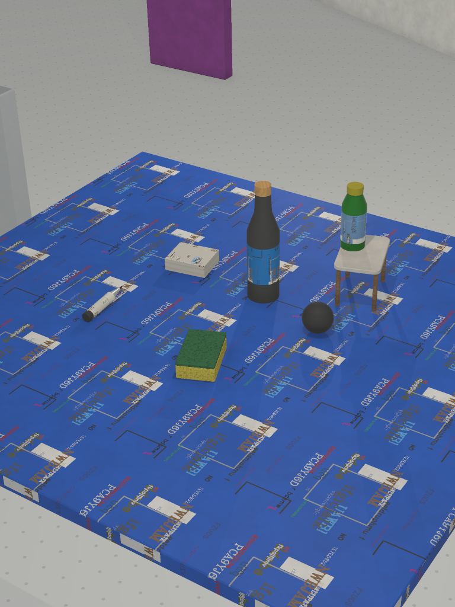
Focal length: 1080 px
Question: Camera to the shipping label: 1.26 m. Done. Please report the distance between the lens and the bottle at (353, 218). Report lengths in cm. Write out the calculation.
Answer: Physical size ≈ 12.9 cm
Edge pixels: (352, 251), (355, 182)
Apparent size = √((355 - 352)² + (251 - 182)²) = 69 px
Depth = focal length · physical size / apparent size = 1080 · 12.9 / 69 = 201.9 cm
